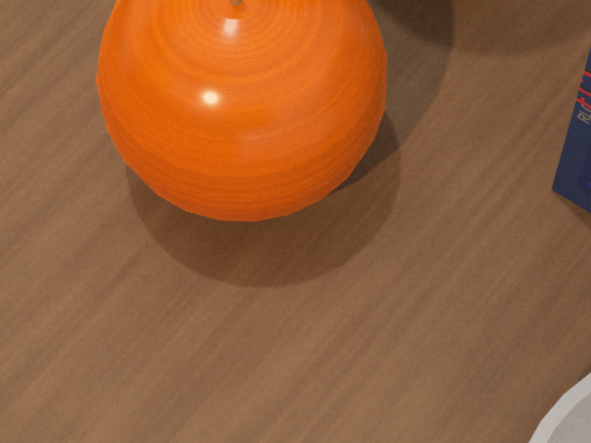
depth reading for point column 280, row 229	34.1 cm.
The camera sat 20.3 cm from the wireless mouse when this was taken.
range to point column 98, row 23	36.6 cm.
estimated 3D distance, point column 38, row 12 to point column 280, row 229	8.4 cm.
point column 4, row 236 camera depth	34.1 cm.
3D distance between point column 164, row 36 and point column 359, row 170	6.7 cm.
